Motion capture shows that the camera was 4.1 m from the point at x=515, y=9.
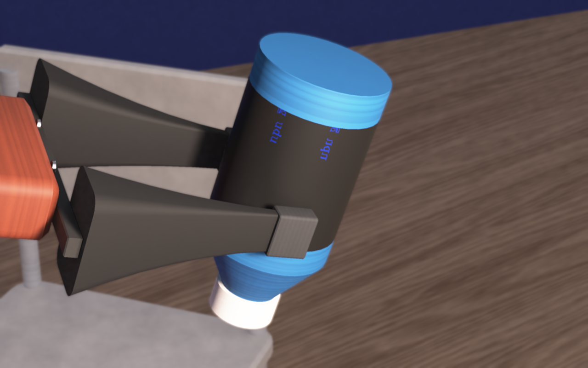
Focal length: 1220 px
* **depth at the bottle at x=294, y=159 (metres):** 0.45
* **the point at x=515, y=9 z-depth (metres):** 4.1
